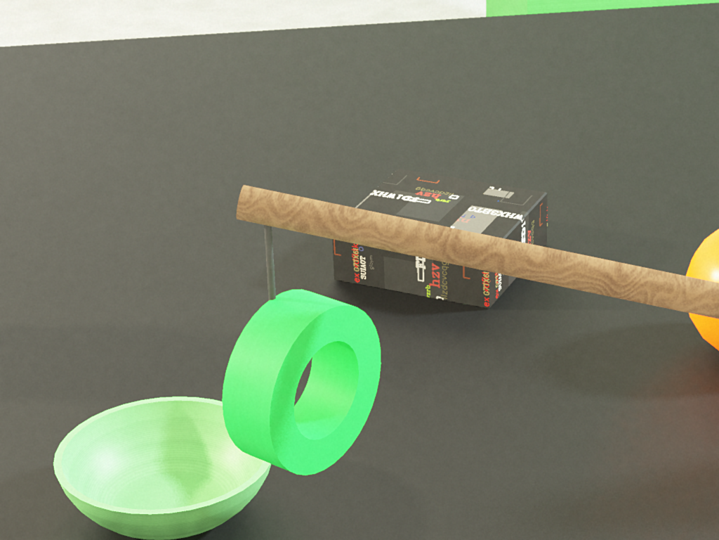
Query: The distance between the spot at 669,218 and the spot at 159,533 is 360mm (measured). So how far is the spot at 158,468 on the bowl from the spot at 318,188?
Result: Around 279mm
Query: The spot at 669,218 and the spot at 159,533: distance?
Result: 360mm
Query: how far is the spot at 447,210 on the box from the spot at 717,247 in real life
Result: Around 148mm
